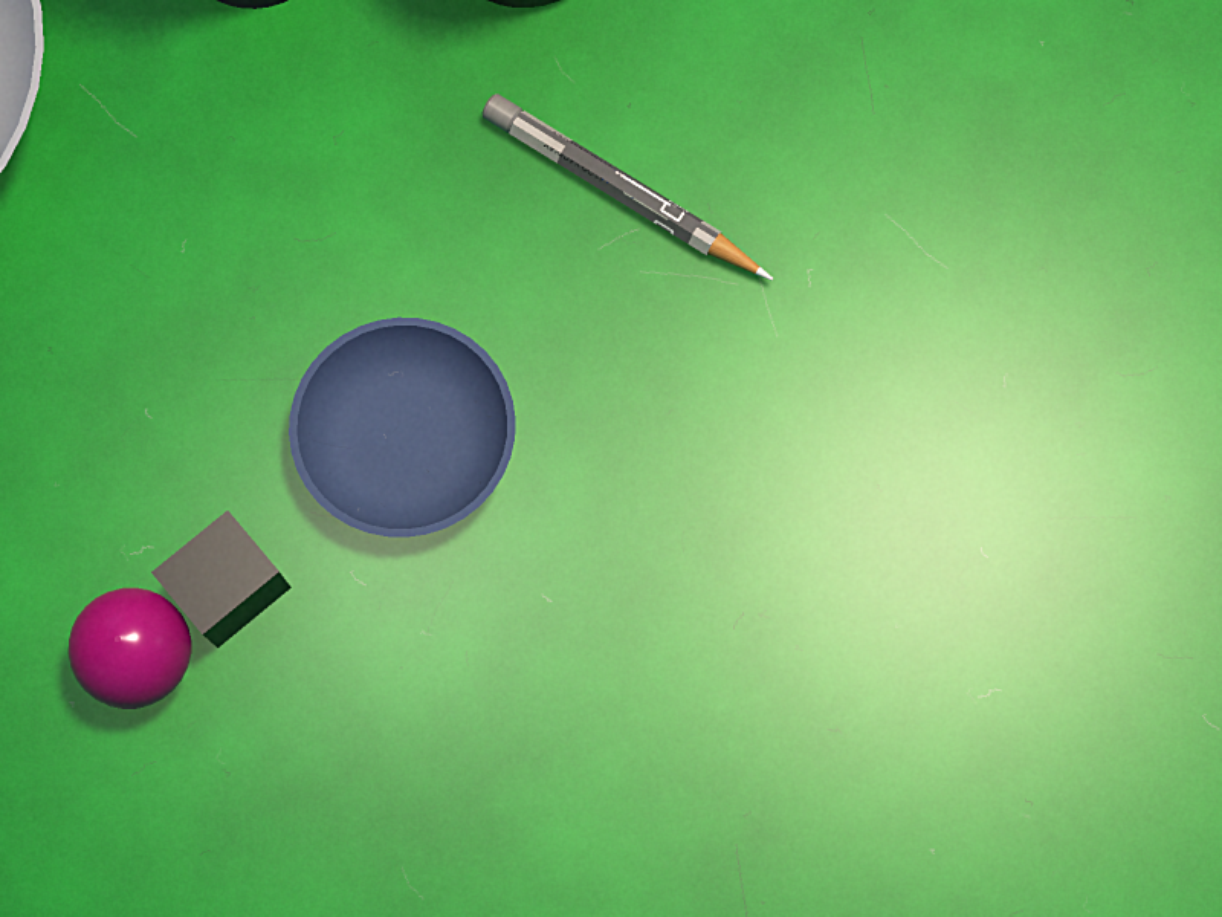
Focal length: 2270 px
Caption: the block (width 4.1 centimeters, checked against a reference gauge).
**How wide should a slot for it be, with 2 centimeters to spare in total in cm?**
6.1 centimeters

